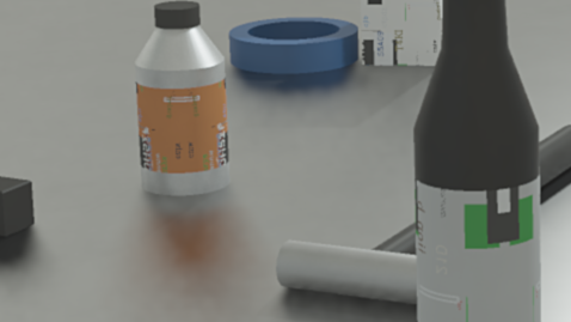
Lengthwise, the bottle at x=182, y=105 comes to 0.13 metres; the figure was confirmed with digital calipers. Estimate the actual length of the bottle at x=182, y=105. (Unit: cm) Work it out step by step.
Physical size = 13.0 cm (given)
No estimate is needed, so the answer is 13.0 cm.
